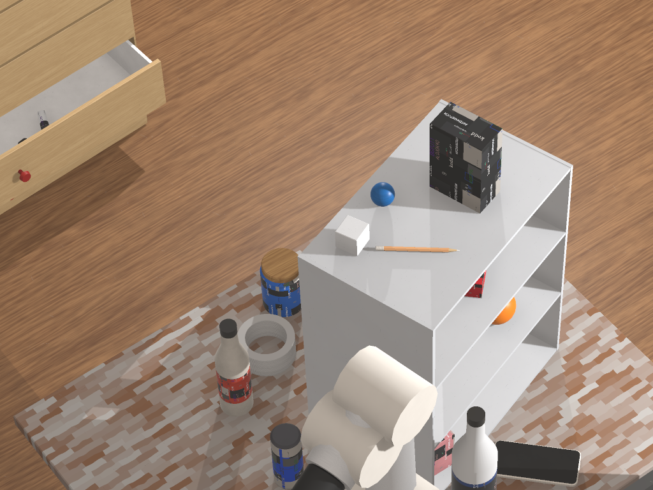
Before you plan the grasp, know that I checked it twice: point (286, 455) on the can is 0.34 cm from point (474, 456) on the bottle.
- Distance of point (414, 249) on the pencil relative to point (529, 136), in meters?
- 2.04 meters.
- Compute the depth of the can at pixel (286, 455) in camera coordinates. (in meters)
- 3.85 meters.
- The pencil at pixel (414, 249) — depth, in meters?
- 3.61 meters.
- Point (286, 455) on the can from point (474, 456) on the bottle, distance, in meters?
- It looks closer to 0.34 meters, so I'd double-check that 0.34 cm.
